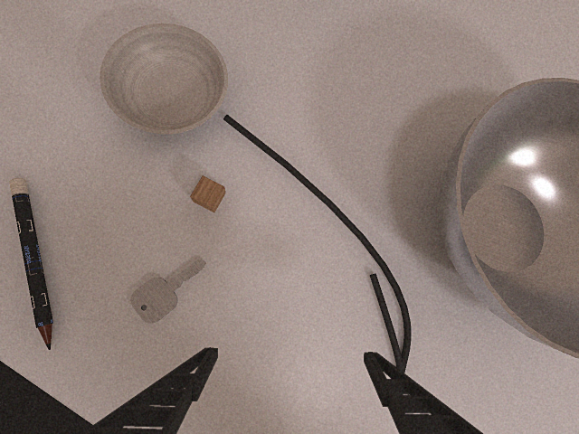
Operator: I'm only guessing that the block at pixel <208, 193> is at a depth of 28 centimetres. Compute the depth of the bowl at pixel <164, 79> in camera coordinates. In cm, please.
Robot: 27.4
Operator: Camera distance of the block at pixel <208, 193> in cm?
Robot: 24.5
